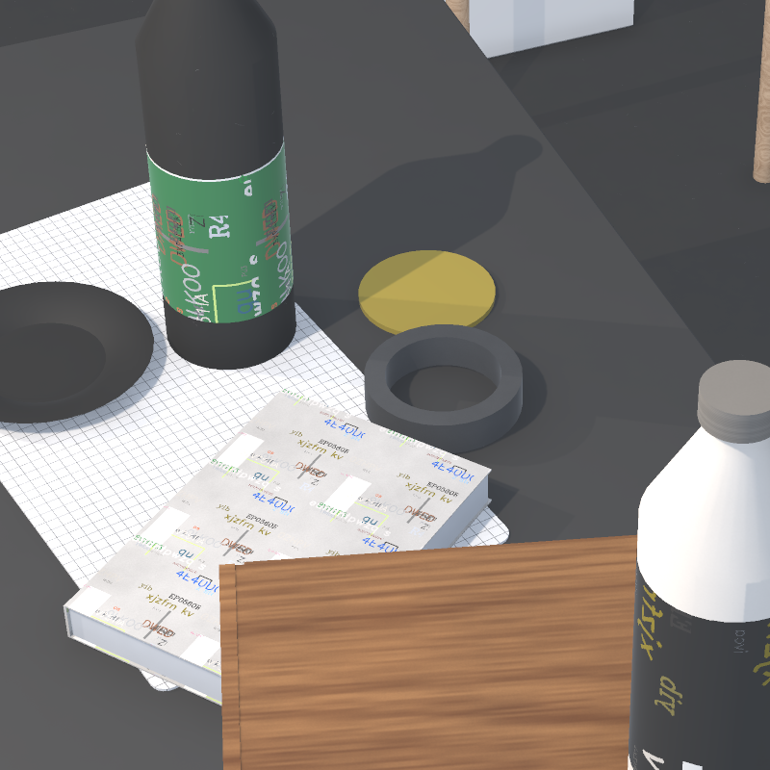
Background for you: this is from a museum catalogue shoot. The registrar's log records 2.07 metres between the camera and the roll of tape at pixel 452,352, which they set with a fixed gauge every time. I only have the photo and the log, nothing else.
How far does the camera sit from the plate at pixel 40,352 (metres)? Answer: 2.08 metres.
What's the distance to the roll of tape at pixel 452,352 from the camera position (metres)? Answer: 2.07 metres.
